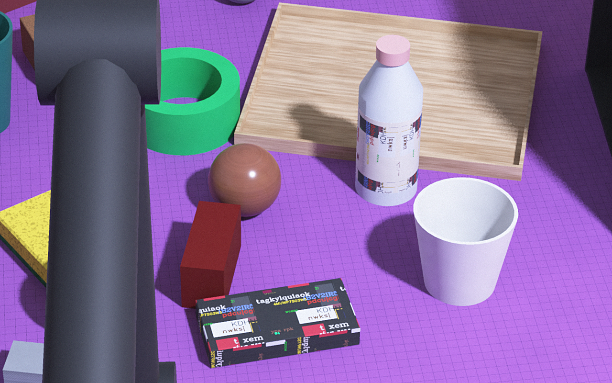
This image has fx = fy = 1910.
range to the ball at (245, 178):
1.7 meters.
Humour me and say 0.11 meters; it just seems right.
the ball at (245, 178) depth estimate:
1.7 meters.
